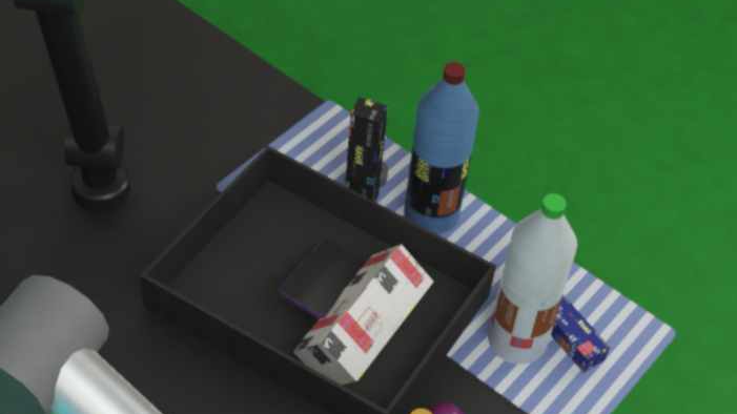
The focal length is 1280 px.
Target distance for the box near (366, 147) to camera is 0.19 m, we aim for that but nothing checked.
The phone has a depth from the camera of 1.82 m.
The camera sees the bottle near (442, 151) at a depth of 1.83 m.
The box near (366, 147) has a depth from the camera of 1.88 m.
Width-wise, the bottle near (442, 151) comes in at 0.08 m.
